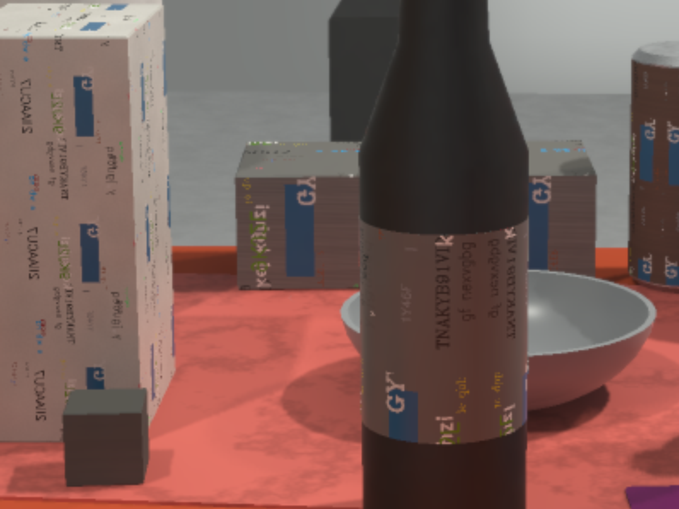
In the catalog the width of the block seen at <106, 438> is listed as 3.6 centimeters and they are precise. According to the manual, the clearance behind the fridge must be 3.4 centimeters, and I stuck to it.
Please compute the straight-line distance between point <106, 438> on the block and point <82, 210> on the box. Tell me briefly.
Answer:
It comes to 10.6 centimeters.
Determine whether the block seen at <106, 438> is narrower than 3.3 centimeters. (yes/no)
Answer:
no
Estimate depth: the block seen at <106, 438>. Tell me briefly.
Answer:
91.2 centimeters from the camera.
